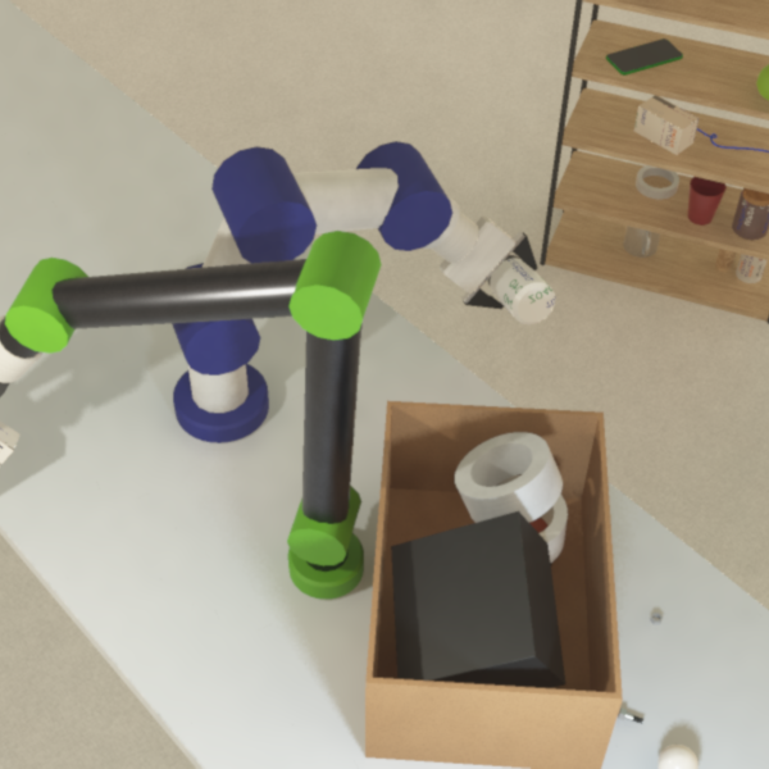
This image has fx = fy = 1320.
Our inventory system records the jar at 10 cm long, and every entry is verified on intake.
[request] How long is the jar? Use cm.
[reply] 10 cm
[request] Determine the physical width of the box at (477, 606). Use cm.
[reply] around 18 cm
